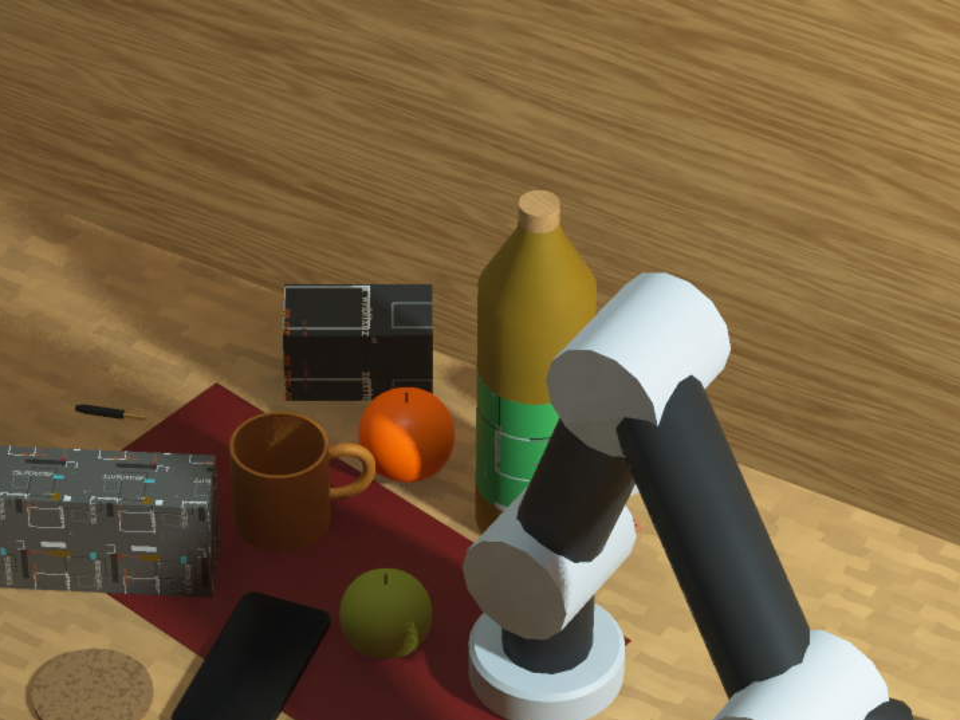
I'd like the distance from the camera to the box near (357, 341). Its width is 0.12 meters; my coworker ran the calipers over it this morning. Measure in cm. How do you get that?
Physical size ≈ 12.0 cm (from the question)
Edges: (283, 342), (432, 342)
Apparent size = 432 - 283 = 149 px
Focal length ≈ 3920 px
Depth = focal length · physical size / apparent size = 3920 · 12.0 / 149 = 315.7 cm
